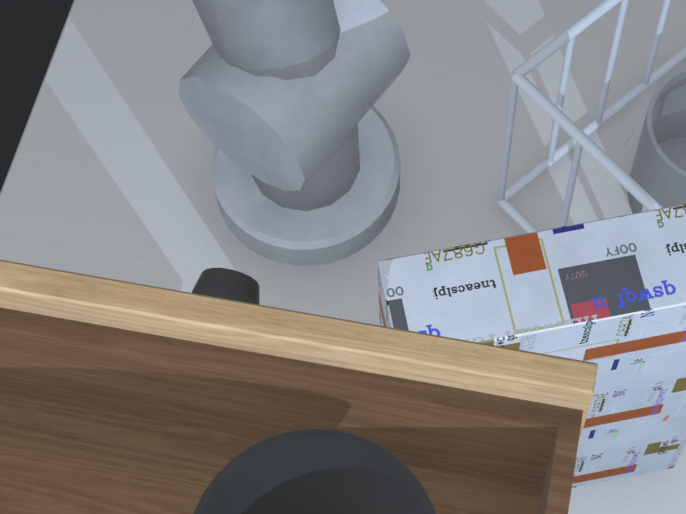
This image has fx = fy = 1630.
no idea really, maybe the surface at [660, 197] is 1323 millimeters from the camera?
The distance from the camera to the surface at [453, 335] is 780 millimeters.
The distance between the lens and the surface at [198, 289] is 651 millimeters.
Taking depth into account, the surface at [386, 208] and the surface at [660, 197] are 183 millimeters apart.
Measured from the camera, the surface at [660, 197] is 1073 millimeters away.
